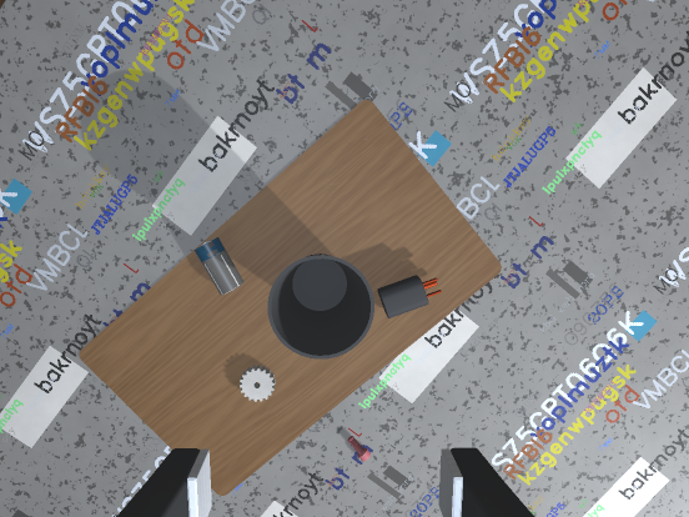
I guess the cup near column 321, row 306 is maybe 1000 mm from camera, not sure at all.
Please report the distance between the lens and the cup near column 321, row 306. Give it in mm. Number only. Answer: 511
